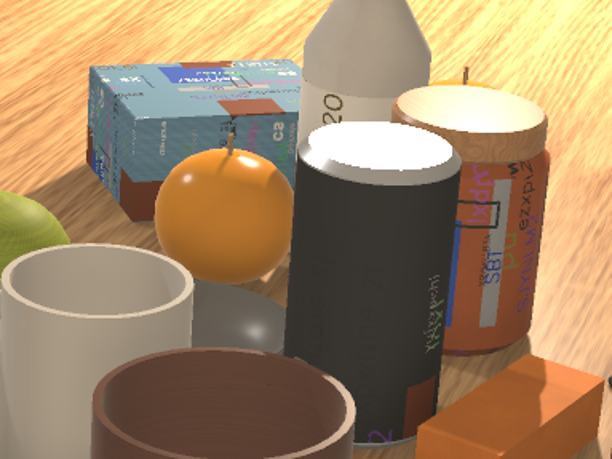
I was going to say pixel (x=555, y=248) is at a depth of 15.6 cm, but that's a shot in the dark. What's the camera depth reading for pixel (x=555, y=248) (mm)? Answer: 1078 mm
